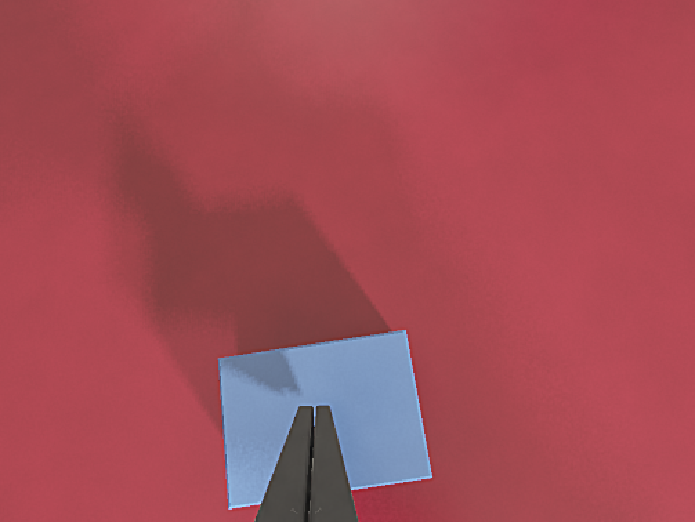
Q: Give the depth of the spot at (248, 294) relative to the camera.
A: 19.9 centimetres
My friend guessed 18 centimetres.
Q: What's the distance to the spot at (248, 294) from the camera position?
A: 19.9 centimetres
